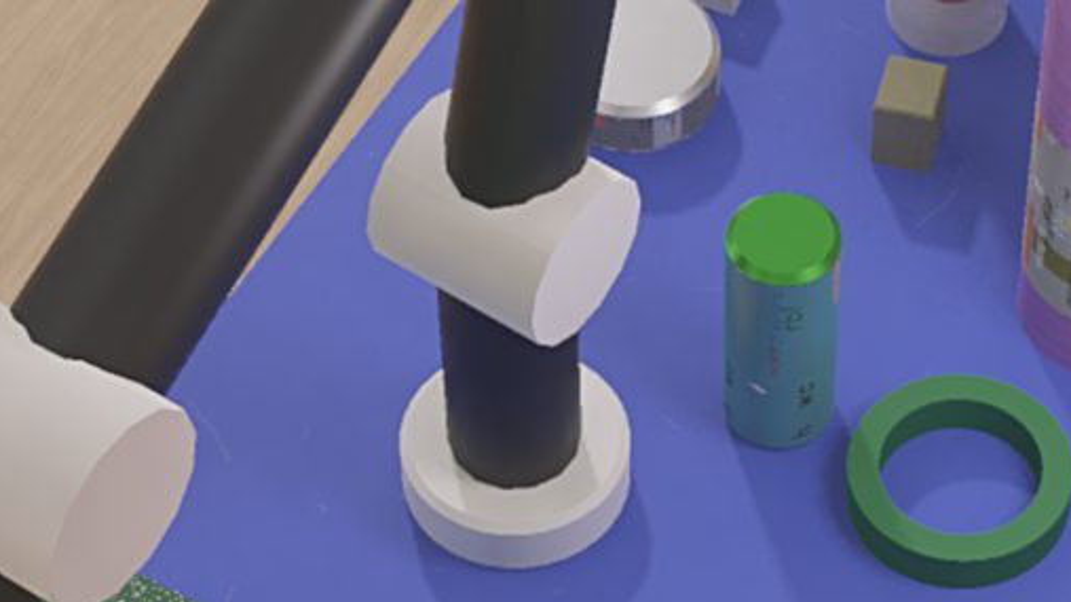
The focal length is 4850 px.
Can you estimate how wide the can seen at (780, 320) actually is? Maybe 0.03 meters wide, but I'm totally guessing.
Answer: Measured across, the can seen at (780, 320) comes to 0.05 meters.
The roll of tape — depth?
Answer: The camera sees the roll of tape at a depth of 2.26 meters.
